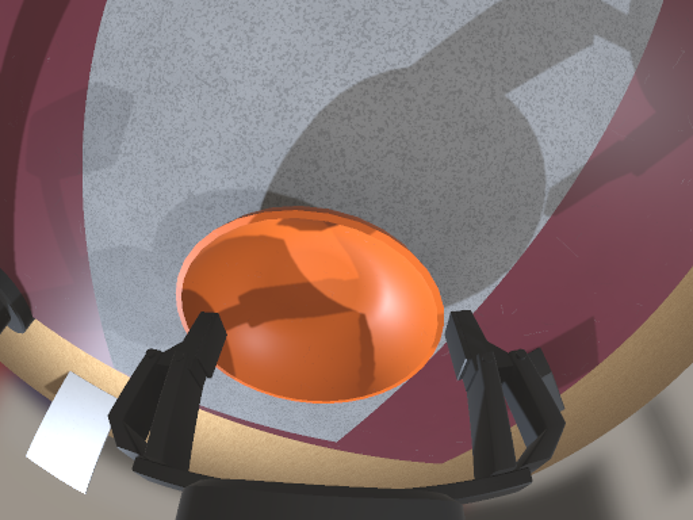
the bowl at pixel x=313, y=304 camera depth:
17.3 cm
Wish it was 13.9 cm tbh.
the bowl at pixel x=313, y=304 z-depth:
17.3 cm
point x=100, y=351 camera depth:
23.1 cm
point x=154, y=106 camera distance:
11.2 cm
